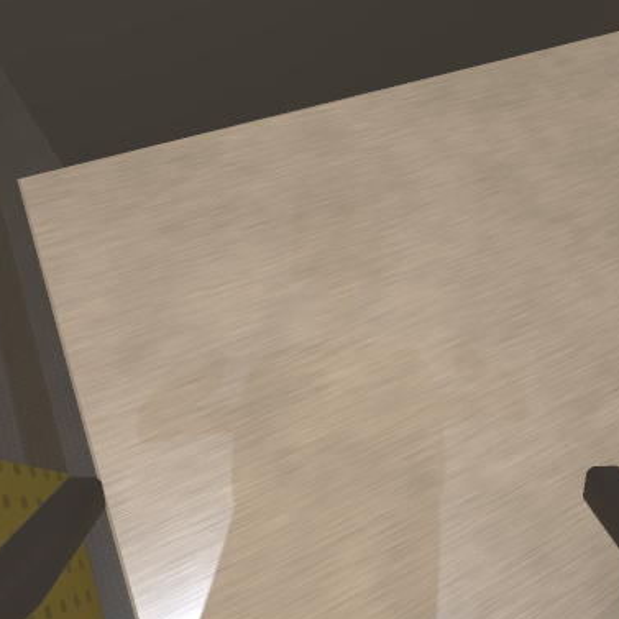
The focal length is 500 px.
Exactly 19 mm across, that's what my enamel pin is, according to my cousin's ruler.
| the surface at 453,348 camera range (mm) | 264 |
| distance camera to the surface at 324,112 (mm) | 322 |
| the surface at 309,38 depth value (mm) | 489 |
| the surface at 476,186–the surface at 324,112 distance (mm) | 109 |
